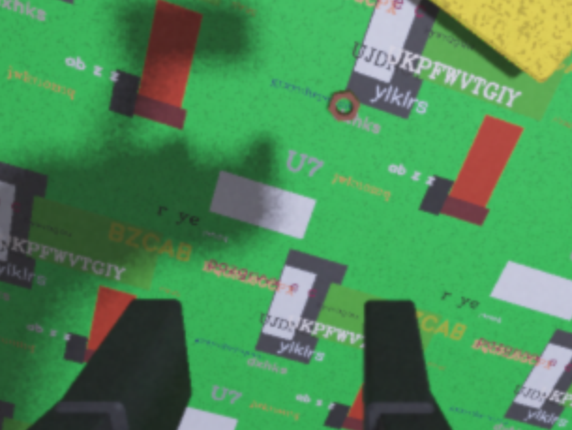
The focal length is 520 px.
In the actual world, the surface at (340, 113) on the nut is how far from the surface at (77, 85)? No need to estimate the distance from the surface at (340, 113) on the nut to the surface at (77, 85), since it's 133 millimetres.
It comes to 133 millimetres.

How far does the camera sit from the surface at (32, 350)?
That's 360 millimetres.

